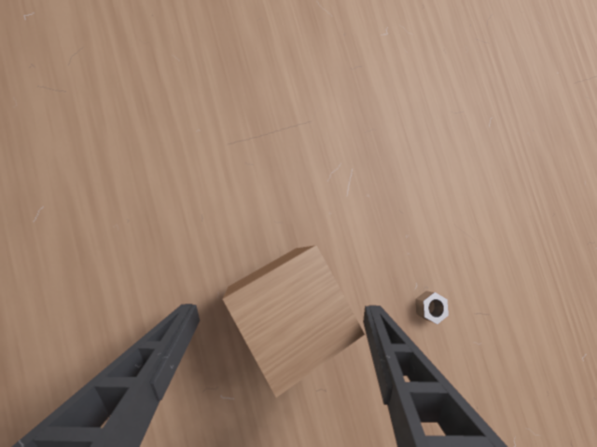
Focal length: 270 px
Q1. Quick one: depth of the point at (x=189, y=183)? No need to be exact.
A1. 12 centimeters.

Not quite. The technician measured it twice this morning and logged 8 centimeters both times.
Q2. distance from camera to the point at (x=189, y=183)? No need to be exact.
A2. 8 centimeters.

